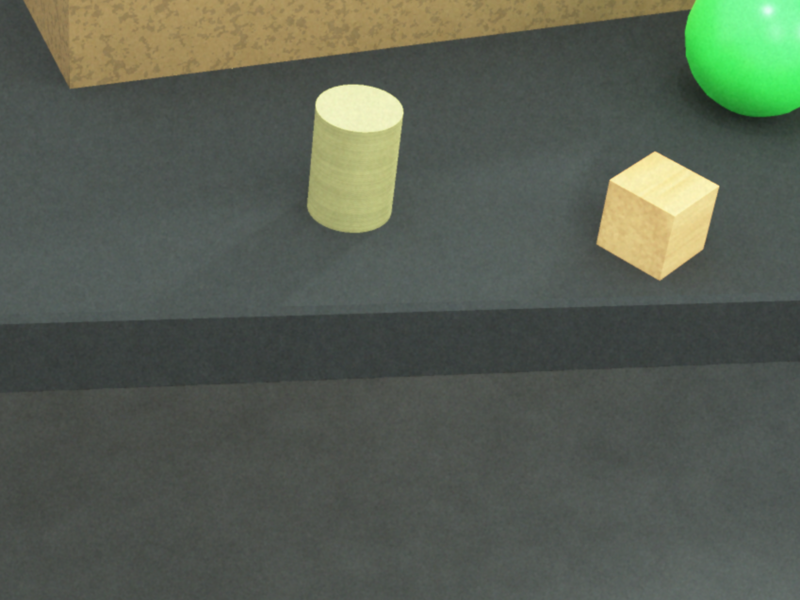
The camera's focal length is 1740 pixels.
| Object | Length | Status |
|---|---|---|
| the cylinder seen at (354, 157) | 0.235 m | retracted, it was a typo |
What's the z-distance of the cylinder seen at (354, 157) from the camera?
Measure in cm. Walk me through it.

Physical size: about 4.7 cm
Edges: (348, 232), (361, 85)
Size in the image = sqrt((361 - 348)^2 + (232 - 85)^2) = 148 px
Distance = focal length * physical size / size in the image = 1740 * 4.7 / 148 = 55.3 cm
